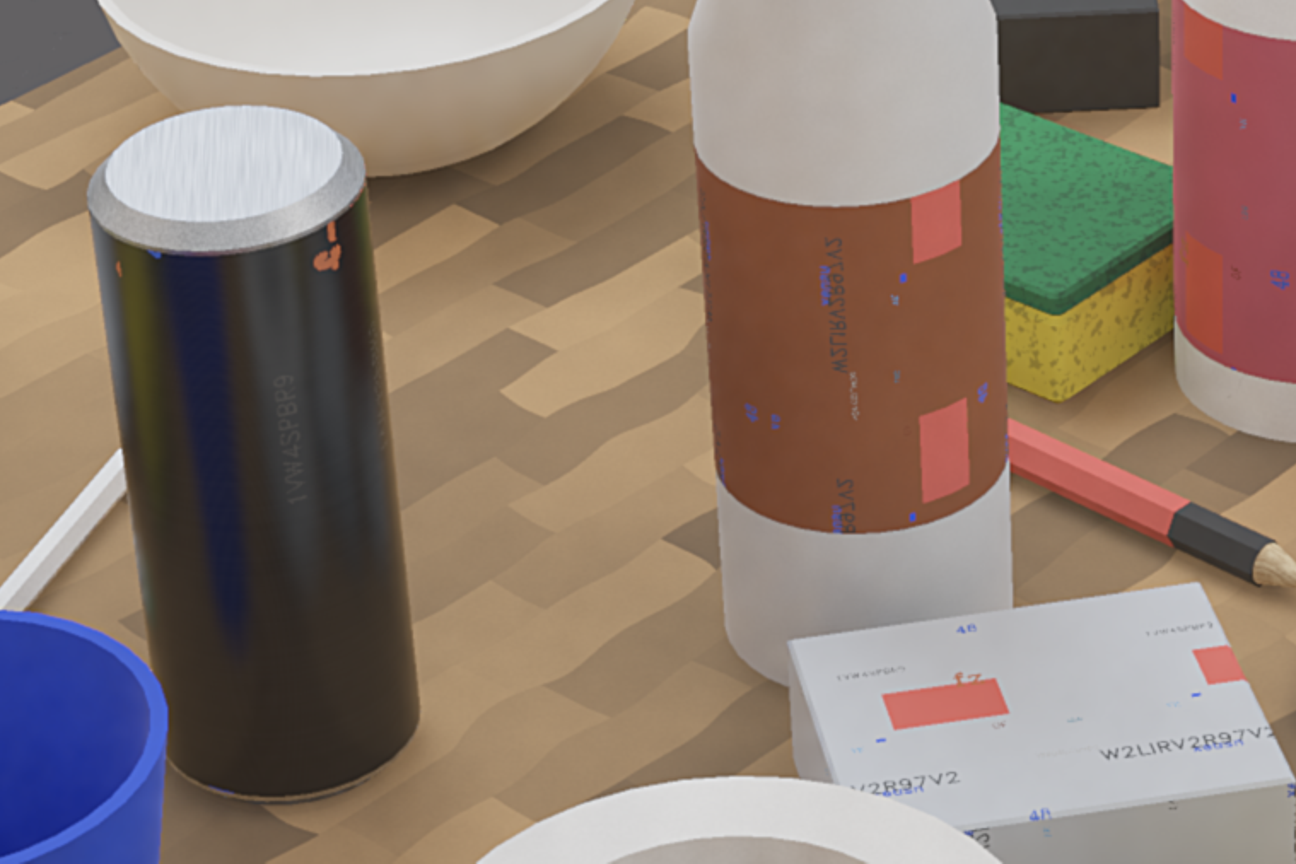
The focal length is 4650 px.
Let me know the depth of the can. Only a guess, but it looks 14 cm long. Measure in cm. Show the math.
True span ≈ 14.0 cm
Edge pixels: (216, 108), (303, 801)
Span in the image = sqrt((303 - 216)^2 + (801 - 108)^2) = 698 px
Distance = focal length * true span / span in the image = 4650 * 14.0 / 698 = 93.3 cm
